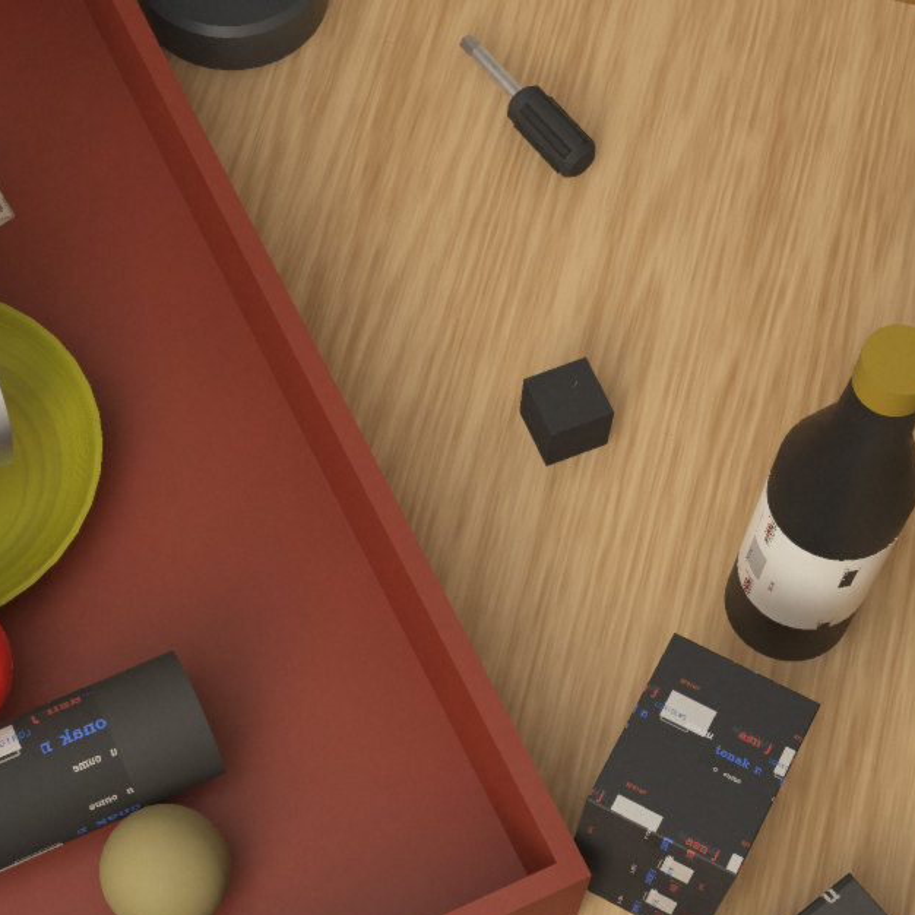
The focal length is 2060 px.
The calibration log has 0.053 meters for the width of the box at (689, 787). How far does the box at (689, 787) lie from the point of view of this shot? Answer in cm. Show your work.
Real span ~ 5.3 cm (as stated)
Opposite edges: (611, 752), (760, 826)
Span in the image = sqrt((760 - 611)**2 + (826 - 752)**2) = 166 px
Distance = focal length * real span / span in the image = 2060 * 5.3 / 166 = 65.8 cm
